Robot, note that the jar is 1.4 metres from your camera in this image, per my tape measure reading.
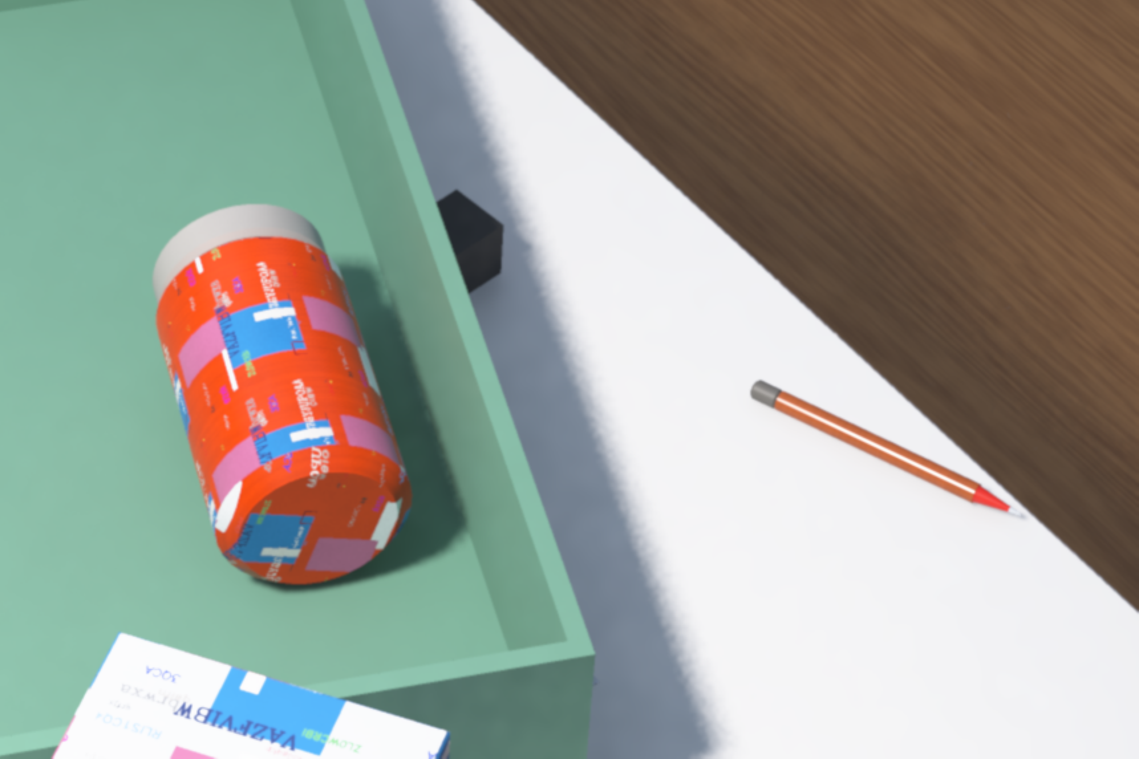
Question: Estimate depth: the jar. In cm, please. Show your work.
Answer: Depth = 140.0 cm (as stated)
So the depth is 140.0 cm.
